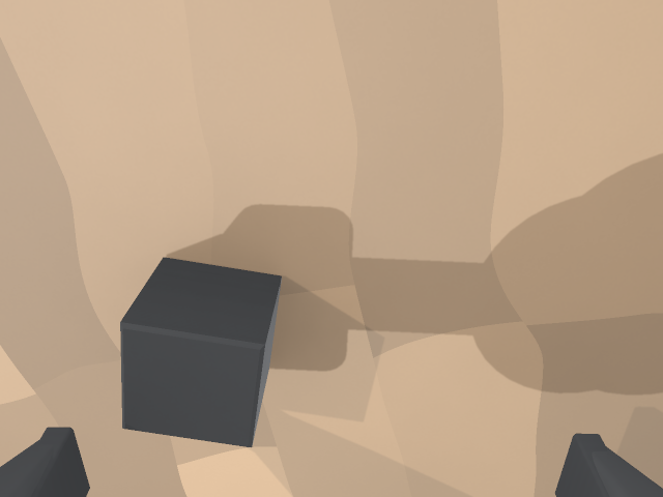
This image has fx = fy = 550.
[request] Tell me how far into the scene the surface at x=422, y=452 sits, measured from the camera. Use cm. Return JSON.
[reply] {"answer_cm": 17}
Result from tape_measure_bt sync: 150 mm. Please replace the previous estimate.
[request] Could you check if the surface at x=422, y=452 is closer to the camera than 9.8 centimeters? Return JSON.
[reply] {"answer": false}
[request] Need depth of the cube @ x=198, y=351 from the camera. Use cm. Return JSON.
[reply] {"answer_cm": 10.3}
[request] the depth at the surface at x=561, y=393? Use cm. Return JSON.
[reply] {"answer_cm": 13.9}
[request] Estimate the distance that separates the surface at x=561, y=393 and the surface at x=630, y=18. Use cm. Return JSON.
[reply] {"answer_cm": 8.7}
